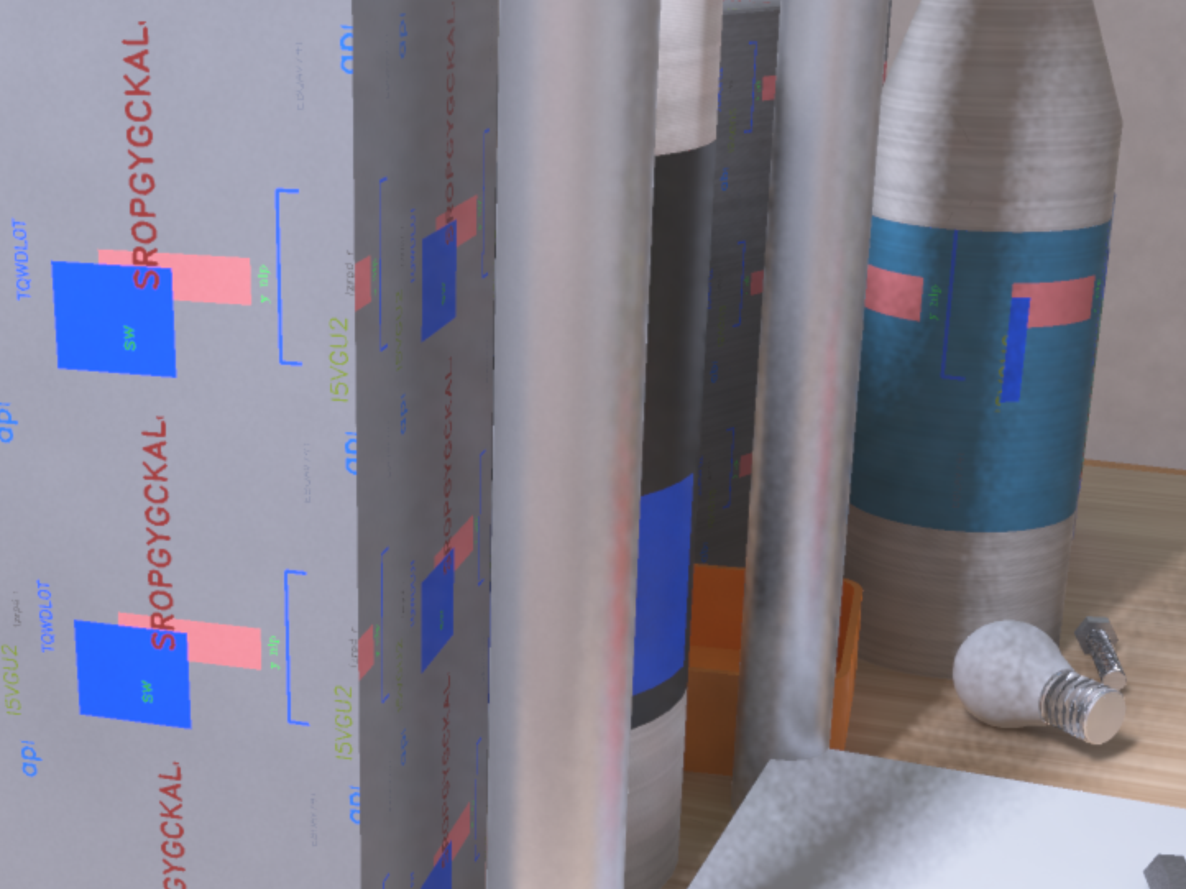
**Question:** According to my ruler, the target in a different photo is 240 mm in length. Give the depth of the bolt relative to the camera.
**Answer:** 515 mm

